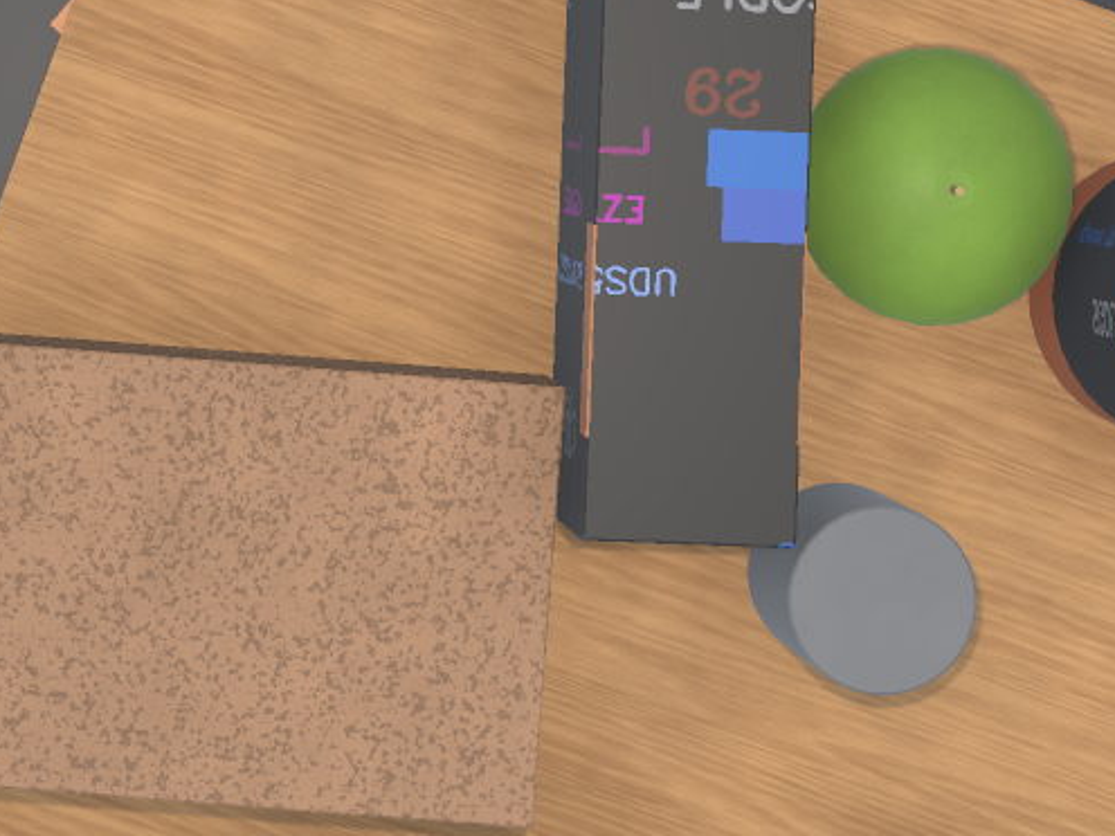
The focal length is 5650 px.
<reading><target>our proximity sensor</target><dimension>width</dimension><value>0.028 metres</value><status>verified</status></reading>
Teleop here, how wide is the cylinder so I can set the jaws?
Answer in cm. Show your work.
Distance from the camera ≈ 163.7 cm
Edge pixels: (796, 536), (956, 656)
Span in the image = √((956 - 796)² + (656 - 536)²) = 200 px
Real span = distance from the camera × span in the image / focal length = 163.7 × 200 / 5650 = 5.8 cm
